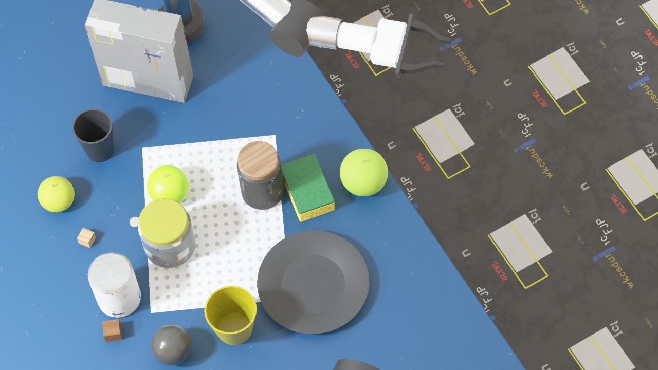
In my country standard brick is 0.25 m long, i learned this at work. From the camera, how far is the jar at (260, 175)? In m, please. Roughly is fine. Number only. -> 2.8
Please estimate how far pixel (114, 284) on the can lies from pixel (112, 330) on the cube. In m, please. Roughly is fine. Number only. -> 0.1
